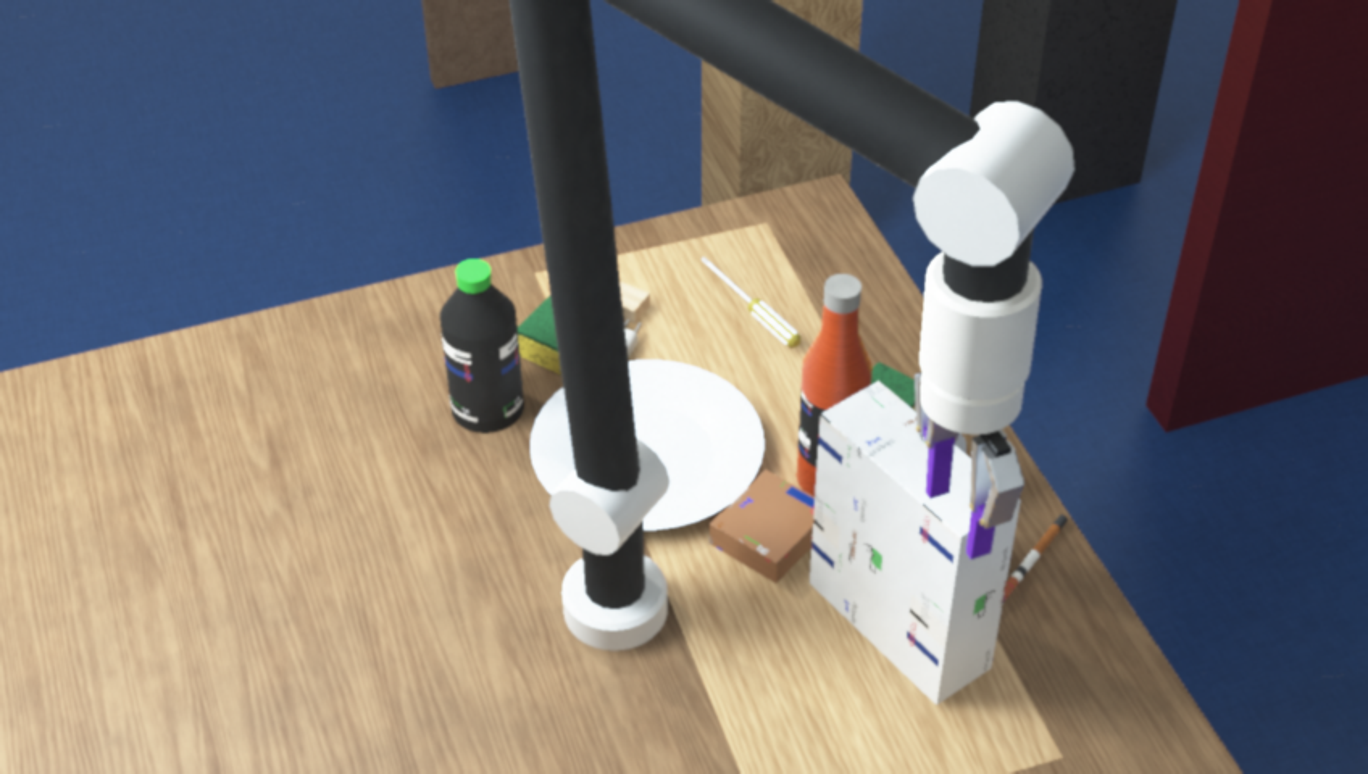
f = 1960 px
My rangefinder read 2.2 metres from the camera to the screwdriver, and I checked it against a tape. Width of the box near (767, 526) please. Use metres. About 0.09 metres.
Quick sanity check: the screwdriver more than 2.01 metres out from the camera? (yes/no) Yes.
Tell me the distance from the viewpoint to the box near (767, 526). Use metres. About 1.96 metres.
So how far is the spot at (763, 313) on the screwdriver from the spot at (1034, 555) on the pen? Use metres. About 0.44 metres.
